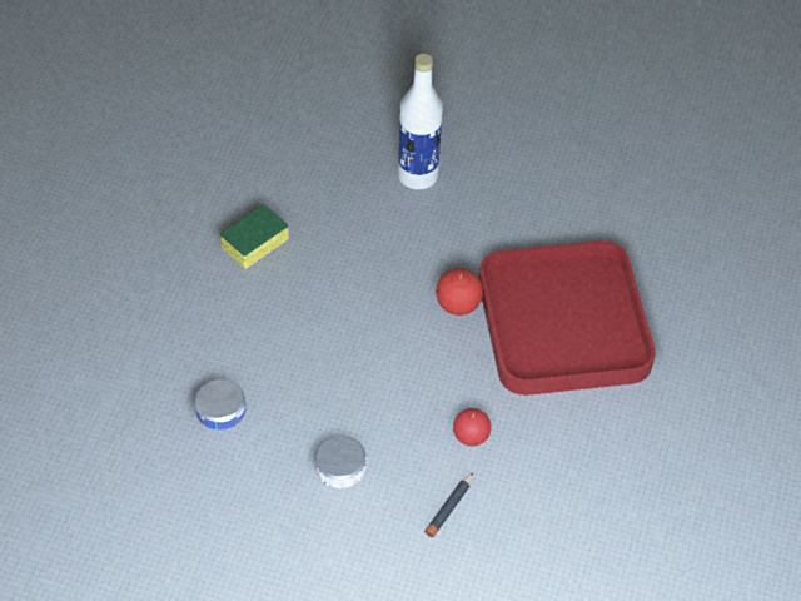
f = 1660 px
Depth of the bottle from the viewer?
9.8ft
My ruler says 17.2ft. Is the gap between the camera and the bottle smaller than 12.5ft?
no
